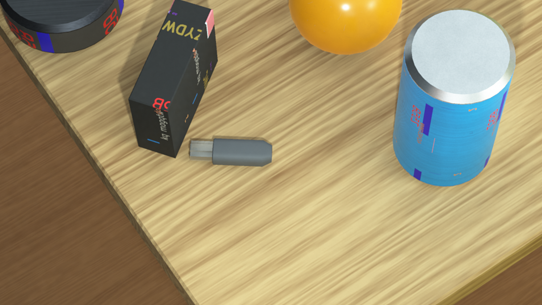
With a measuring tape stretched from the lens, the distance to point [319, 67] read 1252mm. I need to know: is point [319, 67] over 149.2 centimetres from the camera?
No
